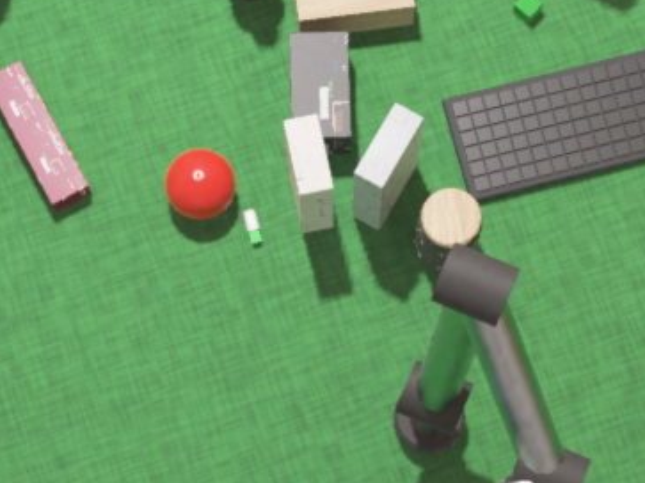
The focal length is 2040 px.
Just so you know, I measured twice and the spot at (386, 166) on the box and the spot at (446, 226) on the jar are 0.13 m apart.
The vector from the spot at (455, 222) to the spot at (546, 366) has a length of 0.27 m.
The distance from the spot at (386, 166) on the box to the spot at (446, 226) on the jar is 0.13 m.
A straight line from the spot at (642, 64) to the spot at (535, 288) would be 0.37 m long.
